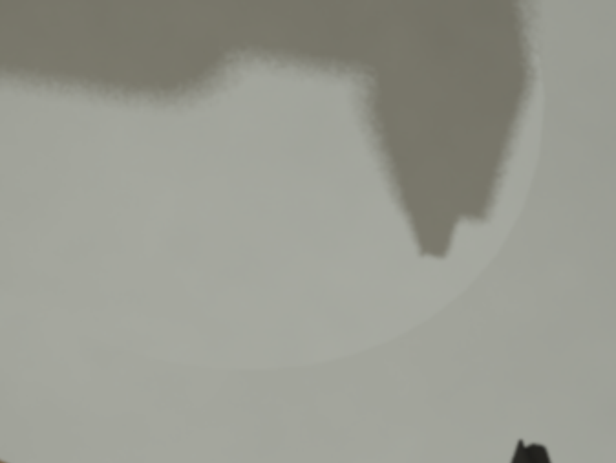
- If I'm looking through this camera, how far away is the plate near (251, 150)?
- 16 cm
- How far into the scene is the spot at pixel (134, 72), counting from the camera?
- 16 cm
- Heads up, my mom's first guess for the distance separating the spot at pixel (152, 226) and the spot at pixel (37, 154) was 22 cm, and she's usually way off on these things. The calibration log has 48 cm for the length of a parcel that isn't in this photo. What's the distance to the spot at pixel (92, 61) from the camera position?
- 15 cm
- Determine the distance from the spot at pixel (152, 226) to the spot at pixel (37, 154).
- 3 cm
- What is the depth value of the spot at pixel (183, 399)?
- 22 cm
